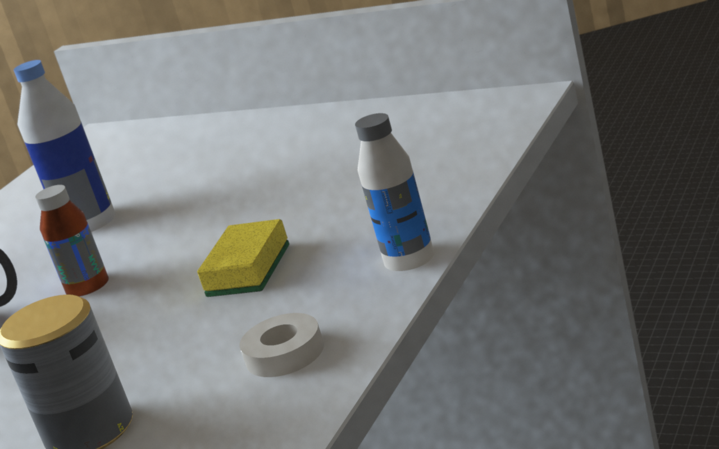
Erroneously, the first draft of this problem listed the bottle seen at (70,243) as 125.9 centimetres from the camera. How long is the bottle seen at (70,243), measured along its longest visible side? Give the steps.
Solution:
Depth ≈ 126.2 cm
Edges: (48, 187), (90, 293)
Size in the image = √((90 − 48)² + (293 − 187)²) = 114 px
Focal length ≈ 1280 px
Real size = depth × size in the image / focal length = 126.2 × 114 / 1280 = 11.2 cm
